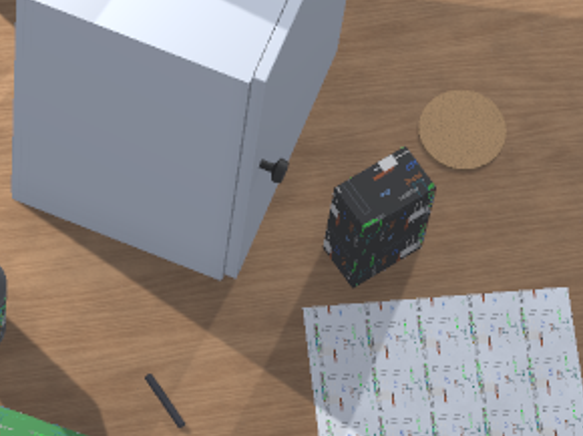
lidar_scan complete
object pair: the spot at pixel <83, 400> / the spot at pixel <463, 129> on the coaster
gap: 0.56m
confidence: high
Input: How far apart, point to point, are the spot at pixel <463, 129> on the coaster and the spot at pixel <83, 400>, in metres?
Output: 0.56m.
